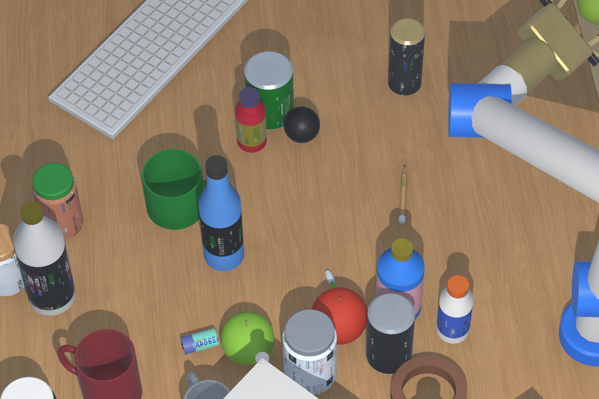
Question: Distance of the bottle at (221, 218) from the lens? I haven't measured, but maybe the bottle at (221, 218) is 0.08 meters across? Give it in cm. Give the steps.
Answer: True size: about 5.8 cm
Edge pixels: (200, 214), (241, 211)
Apparent size = sqrt((241 - 200)^2 + (214 - 211)^2) = 41 px
Focal length: about 1780 px
Depth = focal length * true size / apparent size = 1780 * 5.8 / 41 = 251.8 cm
